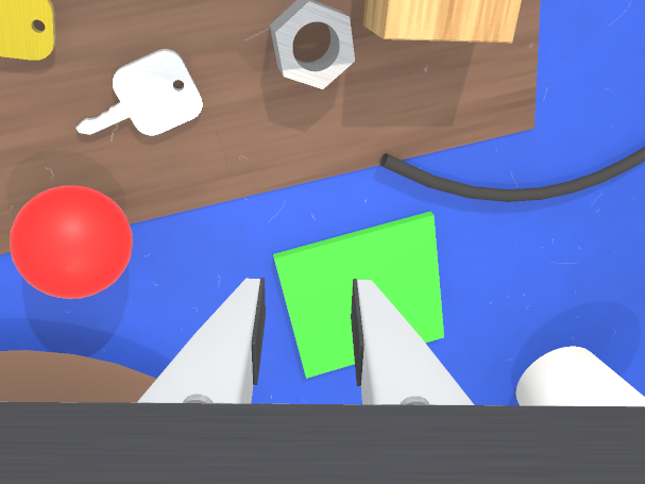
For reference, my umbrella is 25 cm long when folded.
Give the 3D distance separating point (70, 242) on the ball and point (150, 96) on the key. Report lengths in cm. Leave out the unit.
5.7

